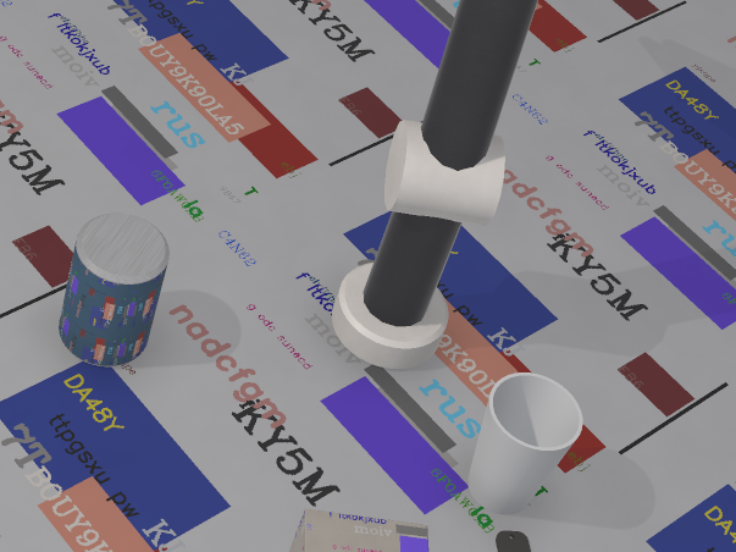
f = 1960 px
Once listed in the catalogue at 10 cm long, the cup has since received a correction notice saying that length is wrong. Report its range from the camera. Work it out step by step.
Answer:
Actual size ≈ 11.5 cm
Opposite edges: (472, 496), (557, 382)
Size in the image = sqrt((557 - 472)^2 + (496 - 382)^2) = 142 px
Distance = focal length * actual size / size in the image = 1960 * 11.5 / 142 = 158.7 cm
